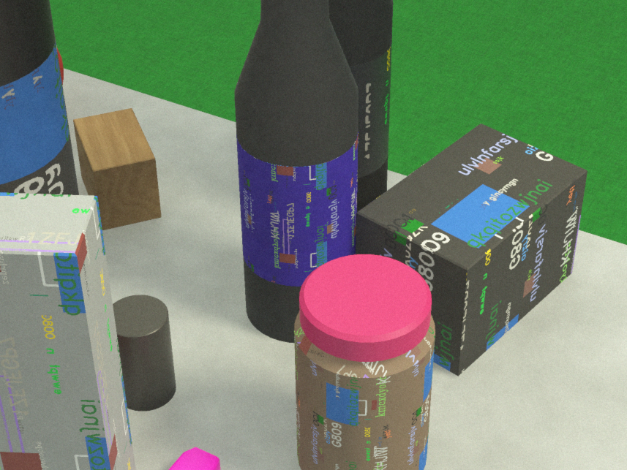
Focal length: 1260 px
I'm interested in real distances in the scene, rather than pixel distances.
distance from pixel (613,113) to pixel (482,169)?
150.9cm.
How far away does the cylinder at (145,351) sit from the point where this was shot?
60.8cm.
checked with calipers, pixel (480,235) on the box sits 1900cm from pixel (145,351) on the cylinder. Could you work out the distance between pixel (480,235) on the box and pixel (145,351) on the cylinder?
That 1900cm doesn't fit this picture. I'd estimate 17.3cm.
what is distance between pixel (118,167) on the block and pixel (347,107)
18.4cm.
